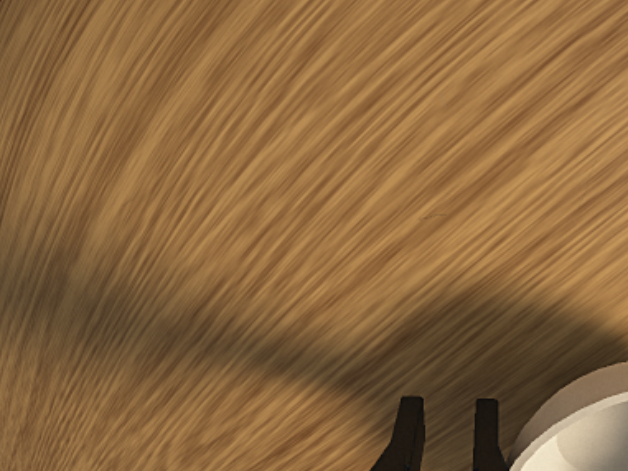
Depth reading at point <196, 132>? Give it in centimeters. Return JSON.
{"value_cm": 15.5}
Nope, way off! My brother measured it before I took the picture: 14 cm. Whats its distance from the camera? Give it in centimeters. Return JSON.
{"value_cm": 14}
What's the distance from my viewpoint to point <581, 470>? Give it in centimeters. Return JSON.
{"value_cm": 13}
